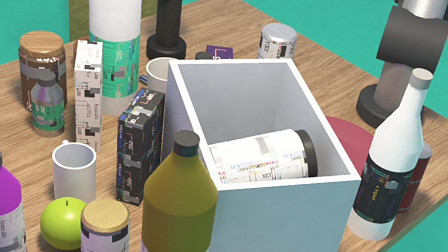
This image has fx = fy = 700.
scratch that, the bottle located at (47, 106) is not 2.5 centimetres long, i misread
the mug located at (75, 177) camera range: 106.6 centimetres
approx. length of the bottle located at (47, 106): 11.8 centimetres
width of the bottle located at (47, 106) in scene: 5.2 centimetres
